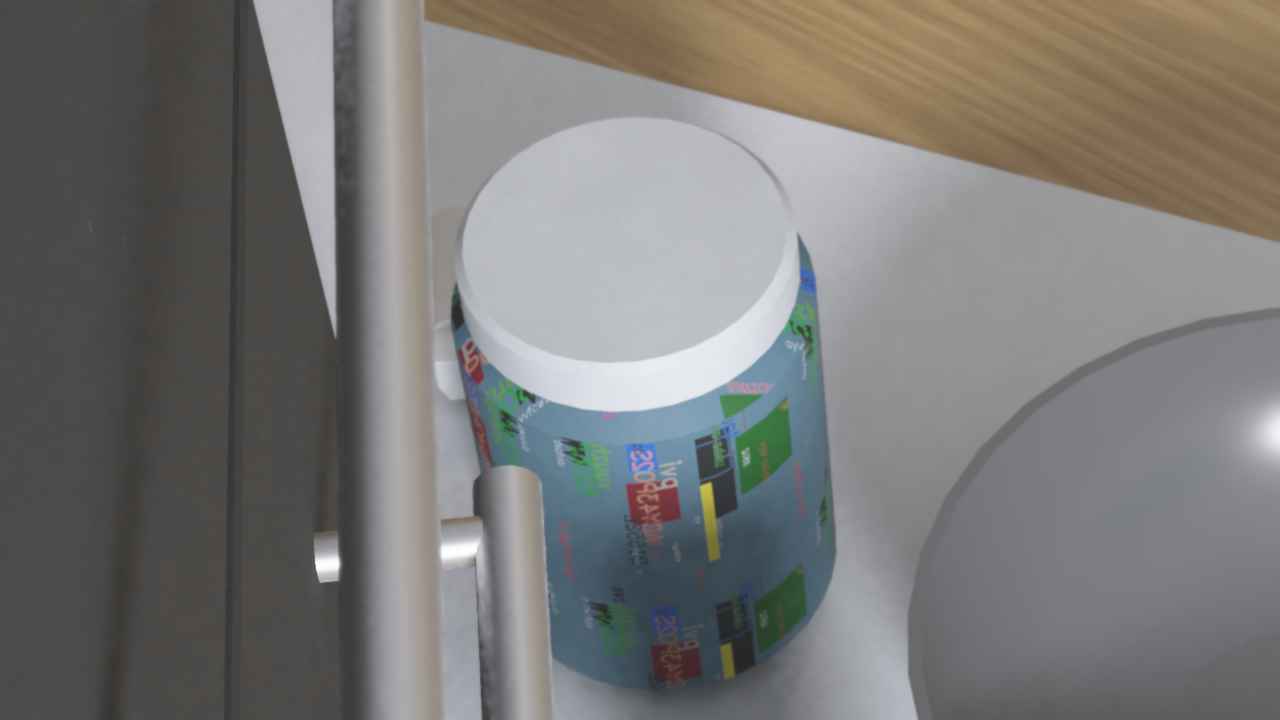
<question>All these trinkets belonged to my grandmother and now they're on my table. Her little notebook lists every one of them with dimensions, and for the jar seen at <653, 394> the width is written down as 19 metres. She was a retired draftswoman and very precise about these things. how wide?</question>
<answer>I think there's been a mix-up: it looks like 0.075 metres, not 19 metres.</answer>
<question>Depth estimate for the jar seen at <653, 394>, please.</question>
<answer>roughly 0.715 metres</answer>
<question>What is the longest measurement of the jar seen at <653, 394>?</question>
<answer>roughly 0.129 metres</answer>
